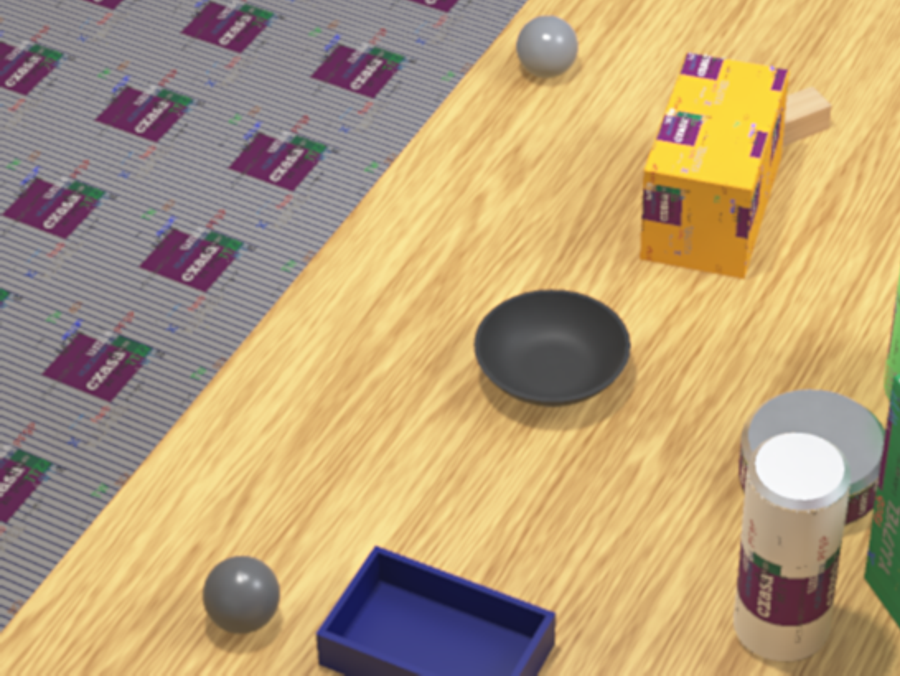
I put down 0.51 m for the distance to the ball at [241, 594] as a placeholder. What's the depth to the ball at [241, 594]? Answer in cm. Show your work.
Physical size ≈ 4.1 cm
Edge pixels: (203, 595), (279, 595)
Size in pixels = 279 - 203 = 76 px
Focal length ≈ 2520 px
Distance = focal length × physical size / size in pixels = 2520 × 4.1 / 76 = 135.9 cm
